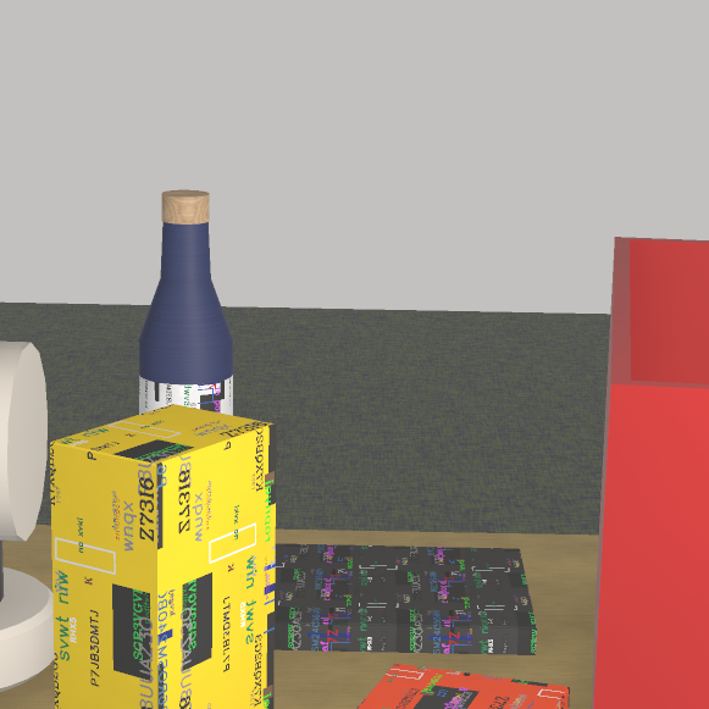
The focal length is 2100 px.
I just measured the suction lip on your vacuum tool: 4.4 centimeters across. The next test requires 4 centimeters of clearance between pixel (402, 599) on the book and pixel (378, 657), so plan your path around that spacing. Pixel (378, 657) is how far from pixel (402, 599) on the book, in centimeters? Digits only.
5.4
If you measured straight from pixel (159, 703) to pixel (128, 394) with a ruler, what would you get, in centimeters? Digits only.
381.8
